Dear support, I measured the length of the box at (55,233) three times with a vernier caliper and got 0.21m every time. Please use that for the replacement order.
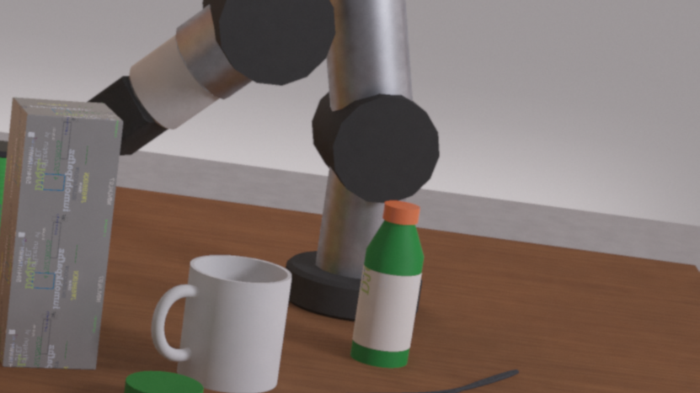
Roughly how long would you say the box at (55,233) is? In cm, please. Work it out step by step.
True span = 21.0 cm (from the question)
There's nothing to calculate: the length is 21.0 cm.
